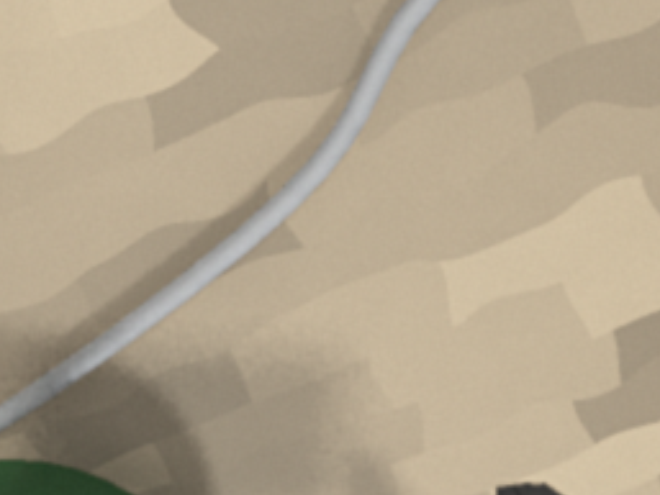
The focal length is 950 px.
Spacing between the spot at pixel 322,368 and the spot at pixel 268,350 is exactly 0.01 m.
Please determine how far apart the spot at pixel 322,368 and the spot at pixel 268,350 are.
0.01 m
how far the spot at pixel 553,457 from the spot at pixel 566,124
0.06 m
